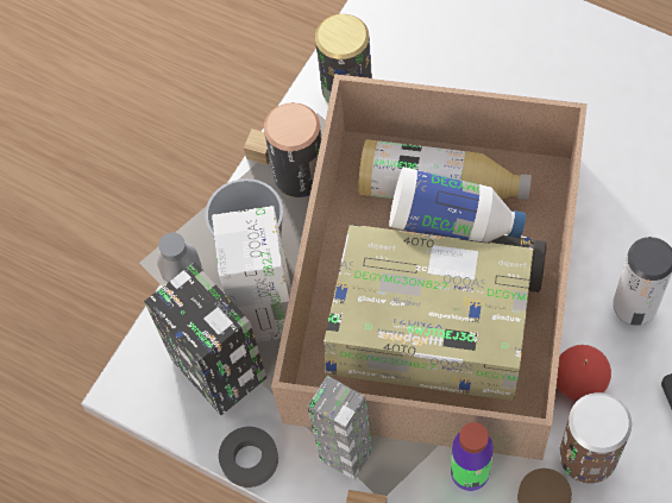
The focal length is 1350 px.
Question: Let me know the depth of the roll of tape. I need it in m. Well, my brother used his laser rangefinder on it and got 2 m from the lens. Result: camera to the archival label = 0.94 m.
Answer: 2 m

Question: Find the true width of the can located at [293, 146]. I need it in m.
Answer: 0.08 m

